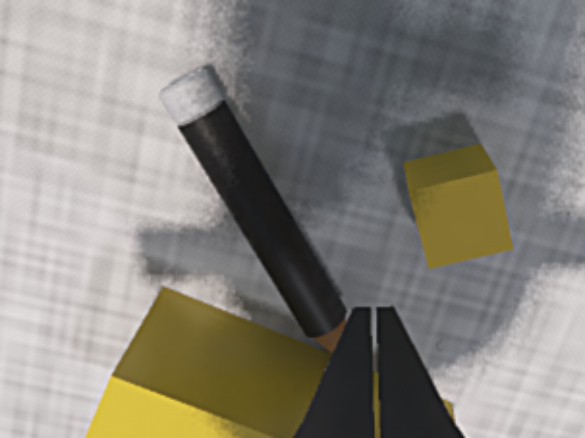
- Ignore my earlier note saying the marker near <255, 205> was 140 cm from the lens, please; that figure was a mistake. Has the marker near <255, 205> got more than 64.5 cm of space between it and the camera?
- nope
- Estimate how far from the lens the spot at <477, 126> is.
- approx. 15.8 cm
